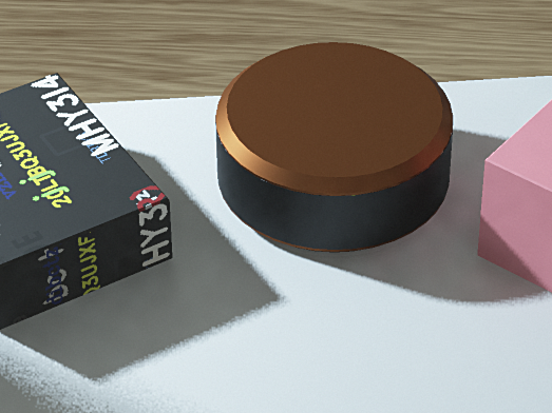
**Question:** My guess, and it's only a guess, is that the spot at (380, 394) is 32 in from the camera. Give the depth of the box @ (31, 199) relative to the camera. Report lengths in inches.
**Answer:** 27.4 in

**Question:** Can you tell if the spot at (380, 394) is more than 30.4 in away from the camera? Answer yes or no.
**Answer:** No

